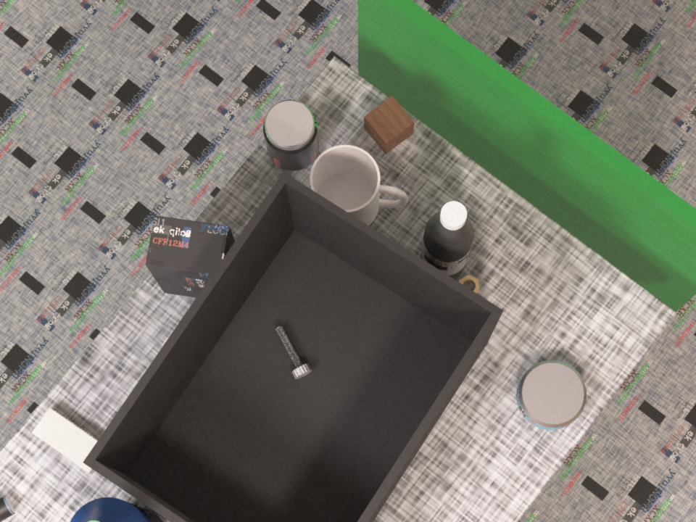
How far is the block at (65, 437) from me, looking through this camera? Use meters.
1.79 meters

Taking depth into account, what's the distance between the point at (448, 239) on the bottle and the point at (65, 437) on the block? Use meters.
0.54 meters

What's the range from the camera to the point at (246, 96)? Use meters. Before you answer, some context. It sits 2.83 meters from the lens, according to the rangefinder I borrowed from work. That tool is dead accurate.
2.83 meters

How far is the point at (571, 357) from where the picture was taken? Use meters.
1.78 meters

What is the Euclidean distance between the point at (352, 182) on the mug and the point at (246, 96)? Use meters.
1.04 meters

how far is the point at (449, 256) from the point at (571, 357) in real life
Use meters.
0.23 meters

